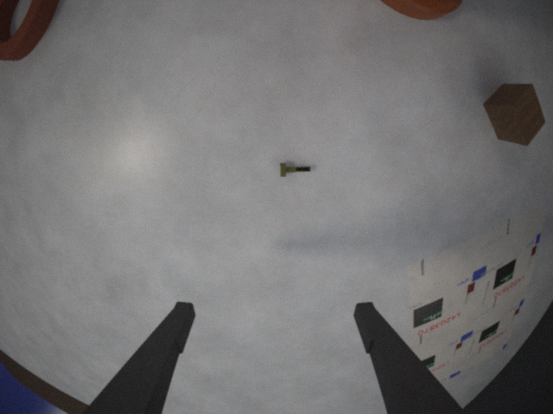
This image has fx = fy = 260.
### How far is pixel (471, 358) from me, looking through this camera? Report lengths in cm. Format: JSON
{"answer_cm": 27.7}

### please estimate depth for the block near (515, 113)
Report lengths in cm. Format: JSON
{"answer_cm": 12.3}

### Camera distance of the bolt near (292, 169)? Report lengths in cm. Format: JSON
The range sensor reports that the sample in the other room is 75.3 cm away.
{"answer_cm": 17.3}

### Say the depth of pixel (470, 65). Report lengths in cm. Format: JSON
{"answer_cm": 14.5}

